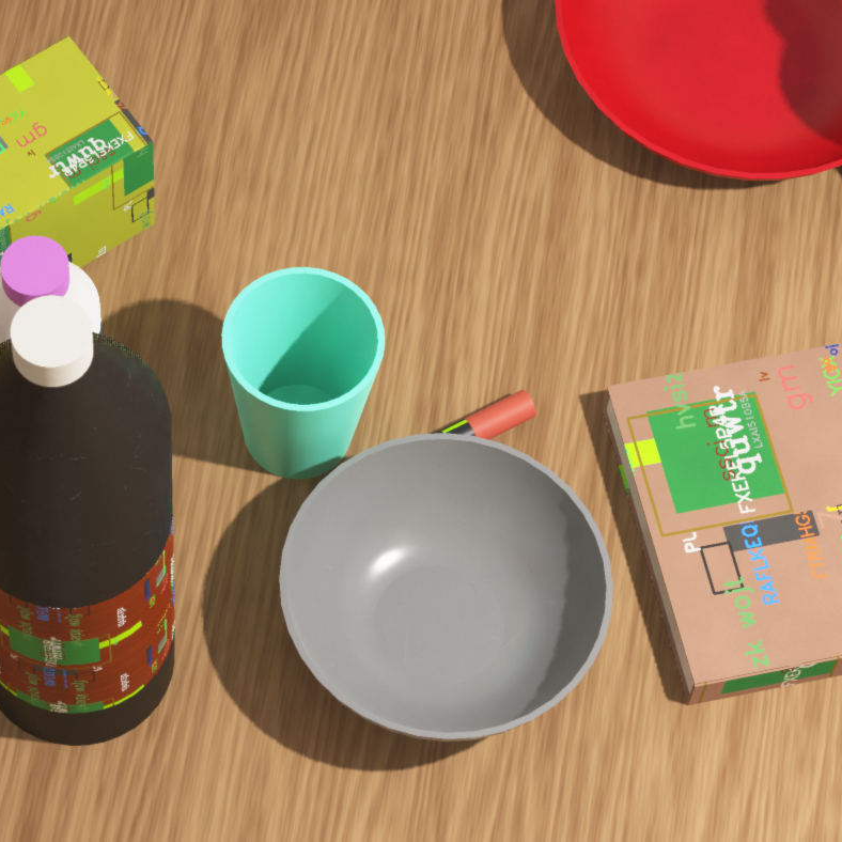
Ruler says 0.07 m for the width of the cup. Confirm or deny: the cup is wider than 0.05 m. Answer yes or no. Yes.
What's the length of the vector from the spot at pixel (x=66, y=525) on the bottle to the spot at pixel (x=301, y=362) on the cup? 0.29 m.
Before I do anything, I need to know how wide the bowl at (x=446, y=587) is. 0.14 m.
